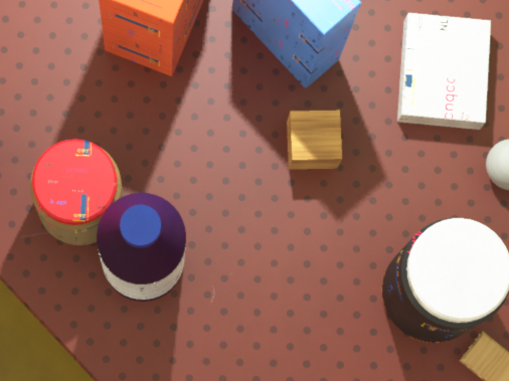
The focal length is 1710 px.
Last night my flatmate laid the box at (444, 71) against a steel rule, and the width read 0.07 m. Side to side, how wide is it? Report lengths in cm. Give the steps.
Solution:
Physical size = 7.0 cm (from the question)
So the width is 7.0 cm.
